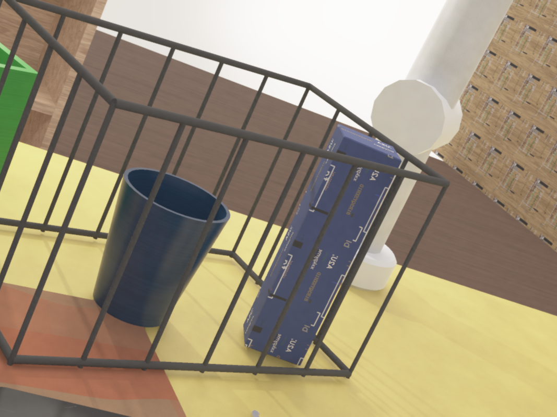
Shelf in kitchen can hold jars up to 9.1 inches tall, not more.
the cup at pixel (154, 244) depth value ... 27.4 inches
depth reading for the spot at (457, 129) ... 39.8 inches
